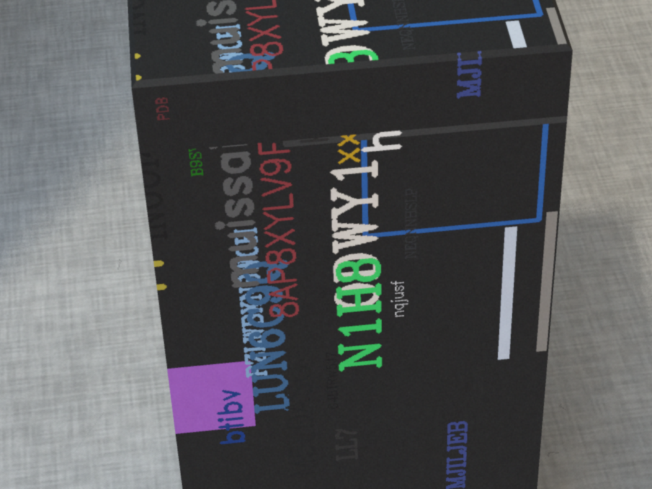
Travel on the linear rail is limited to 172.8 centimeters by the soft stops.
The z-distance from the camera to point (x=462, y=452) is 33.2 centimeters.
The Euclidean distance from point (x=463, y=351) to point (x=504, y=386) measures 1.3 centimeters.
